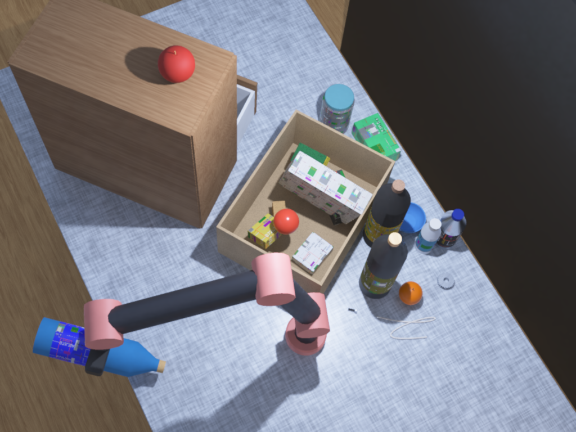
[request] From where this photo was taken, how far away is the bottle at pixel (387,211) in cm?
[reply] The depth at the bottle at pixel (387,211) is 201cm.
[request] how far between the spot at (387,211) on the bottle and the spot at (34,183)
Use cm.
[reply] The spot at (387,211) on the bottle and the spot at (34,183) are 153cm apart.
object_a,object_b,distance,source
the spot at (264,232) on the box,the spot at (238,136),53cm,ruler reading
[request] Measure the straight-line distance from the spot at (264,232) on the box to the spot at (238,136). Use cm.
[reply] The direct distance between the spot at (264,232) on the box and the spot at (238,136) works out to 53cm.
